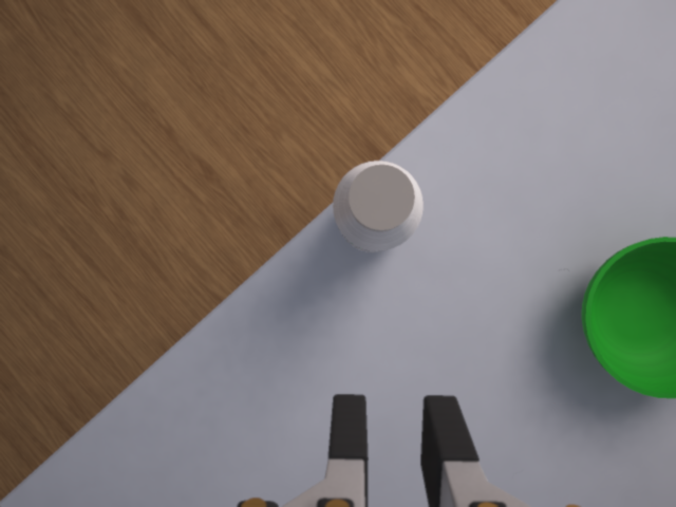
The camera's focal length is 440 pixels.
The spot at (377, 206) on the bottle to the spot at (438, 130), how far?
About 139 mm, straight-line.

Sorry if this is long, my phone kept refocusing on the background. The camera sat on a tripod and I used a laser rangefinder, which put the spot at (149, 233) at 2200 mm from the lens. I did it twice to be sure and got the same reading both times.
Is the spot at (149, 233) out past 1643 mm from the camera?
yep

